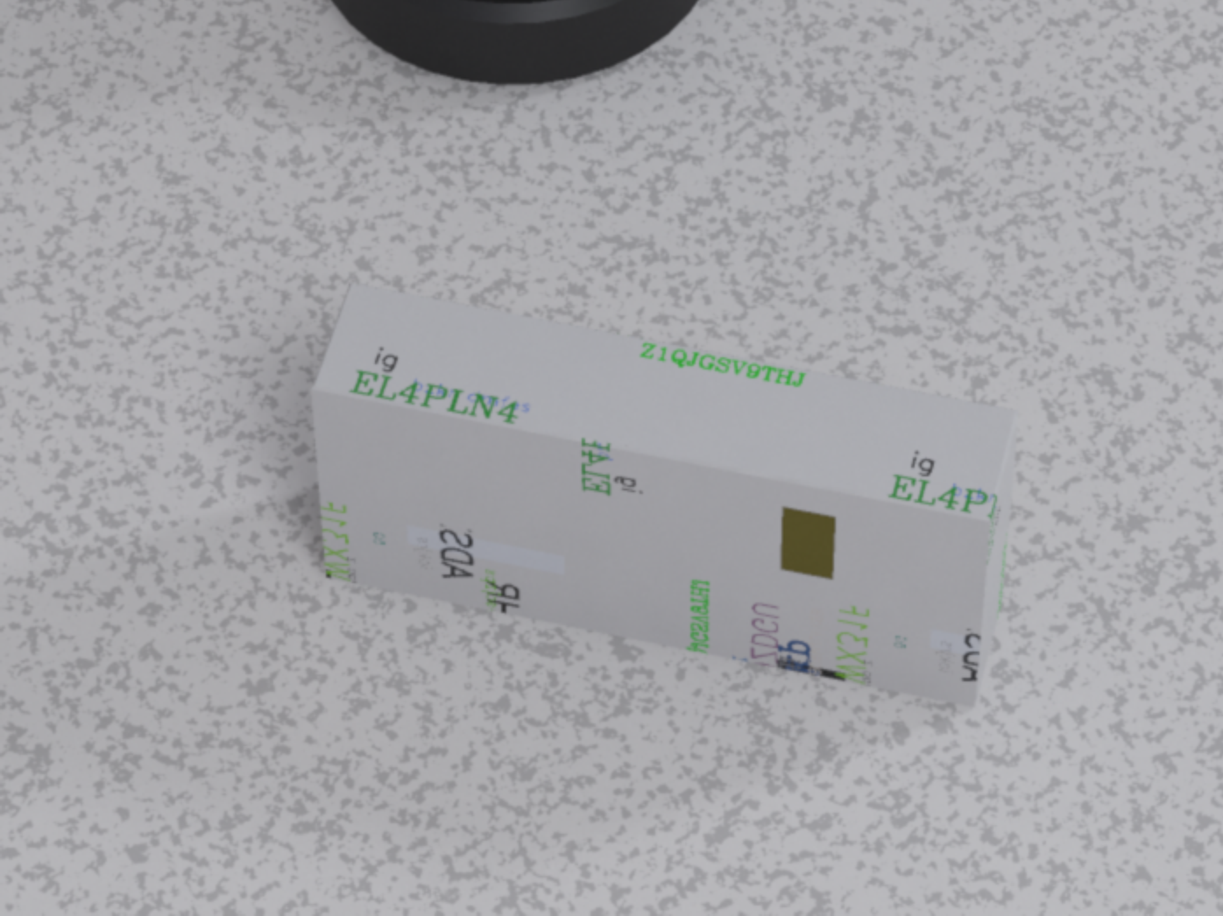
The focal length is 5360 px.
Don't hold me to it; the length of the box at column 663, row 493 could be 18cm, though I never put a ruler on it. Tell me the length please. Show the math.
Distance ≈ 141.3 cm
Edge pixels: (313, 427), (1005, 560)
Span in pixels = sqrt((1005 - 313)^2 + (560 - 427)^2) = 705 px
True span = distance * span in pixels / focal length = 141.3 * 705 / 5360 = 18.6 cm
